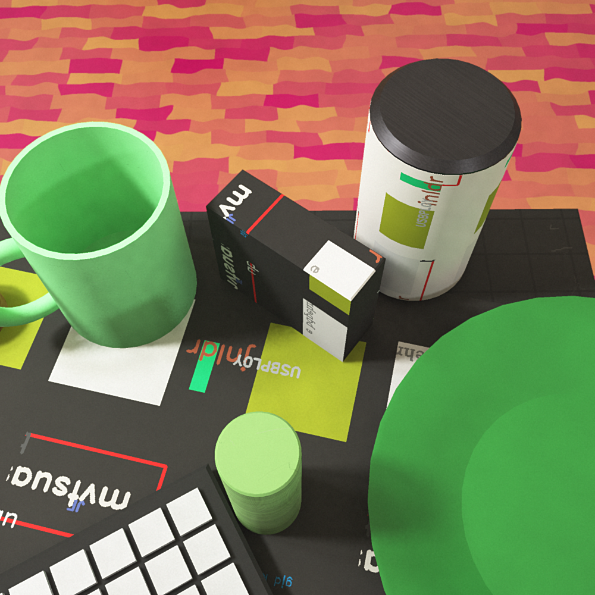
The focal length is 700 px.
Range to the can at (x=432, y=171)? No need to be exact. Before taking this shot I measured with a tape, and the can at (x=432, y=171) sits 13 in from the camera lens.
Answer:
Using the given value, 13 in.
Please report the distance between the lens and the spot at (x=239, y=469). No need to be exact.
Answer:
The depth is 12 in.
